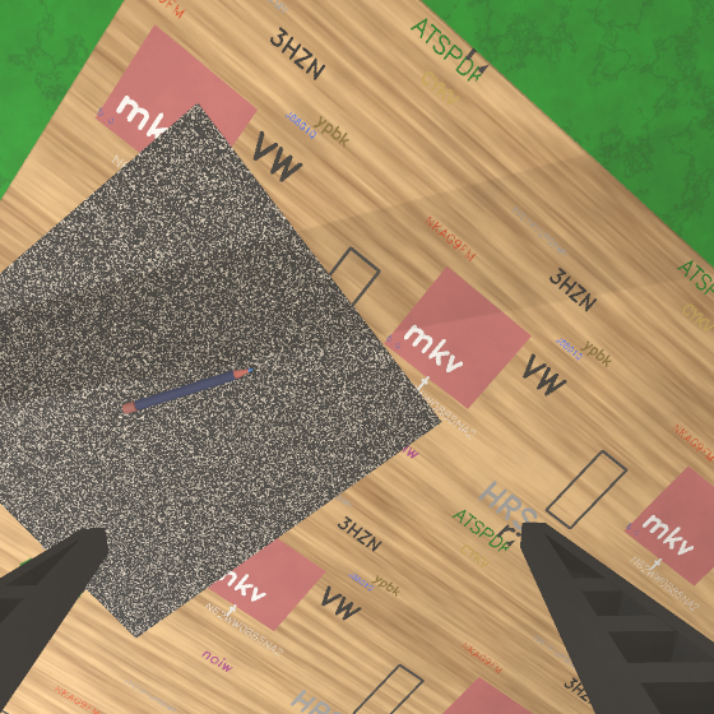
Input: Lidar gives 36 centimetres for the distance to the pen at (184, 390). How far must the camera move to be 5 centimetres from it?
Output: 31 centimetres
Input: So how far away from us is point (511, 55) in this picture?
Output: 89.1 centimetres
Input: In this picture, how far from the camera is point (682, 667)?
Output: 6.2 centimetres
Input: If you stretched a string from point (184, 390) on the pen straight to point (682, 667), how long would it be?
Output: 33.9 centimetres
